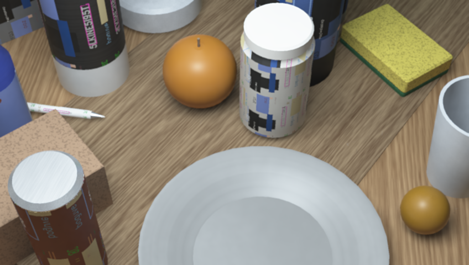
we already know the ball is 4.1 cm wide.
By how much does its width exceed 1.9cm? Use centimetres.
2.2
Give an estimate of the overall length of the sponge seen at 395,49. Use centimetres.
10.6
